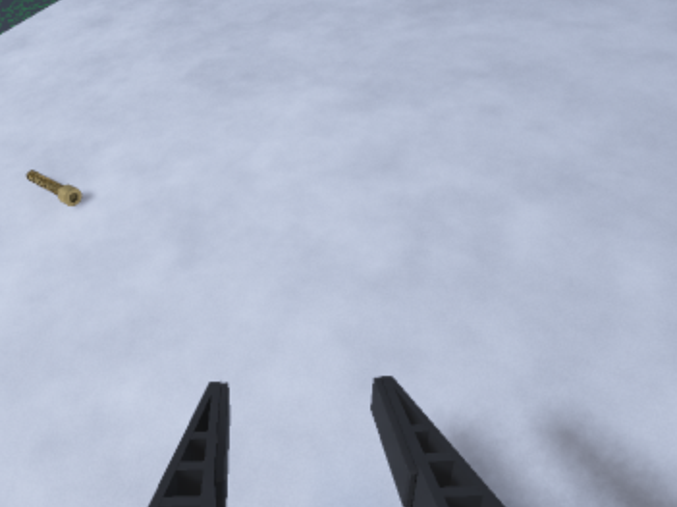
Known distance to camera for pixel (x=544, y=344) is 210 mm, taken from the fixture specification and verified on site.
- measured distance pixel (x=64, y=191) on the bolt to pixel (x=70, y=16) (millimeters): 363
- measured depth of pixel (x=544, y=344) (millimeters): 210
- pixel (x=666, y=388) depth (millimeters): 198
